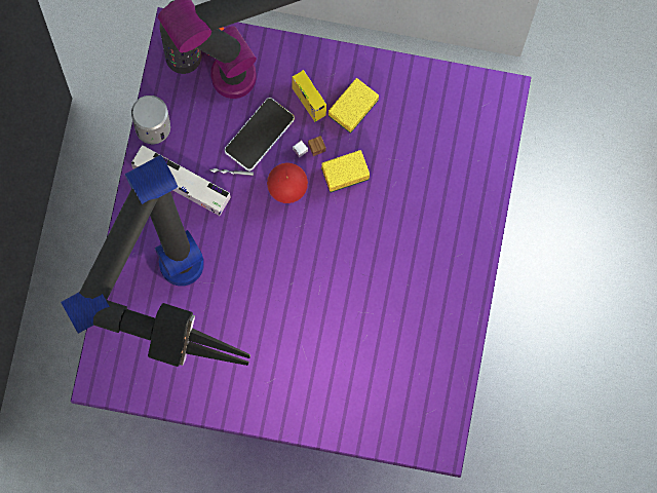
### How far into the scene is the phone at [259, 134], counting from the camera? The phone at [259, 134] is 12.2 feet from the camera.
12.2 feet

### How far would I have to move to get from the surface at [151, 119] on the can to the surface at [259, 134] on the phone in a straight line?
about 0.7 feet

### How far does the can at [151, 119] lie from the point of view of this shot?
about 11.9 feet

